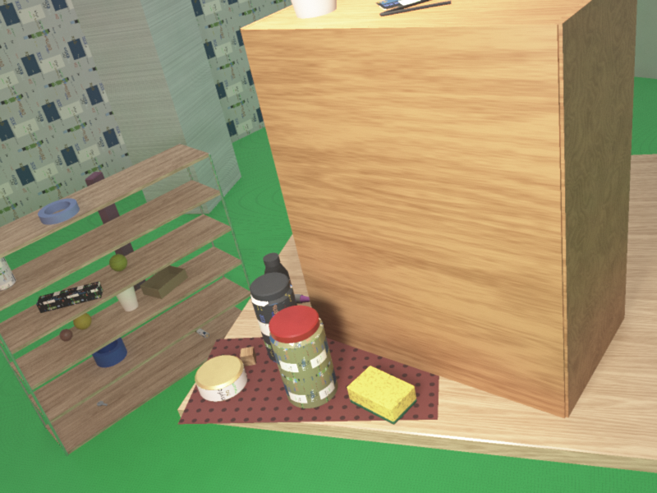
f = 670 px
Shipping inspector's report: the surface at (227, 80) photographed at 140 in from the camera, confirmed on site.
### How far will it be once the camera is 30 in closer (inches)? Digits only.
110

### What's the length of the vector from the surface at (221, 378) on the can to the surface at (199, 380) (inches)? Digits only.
1.4

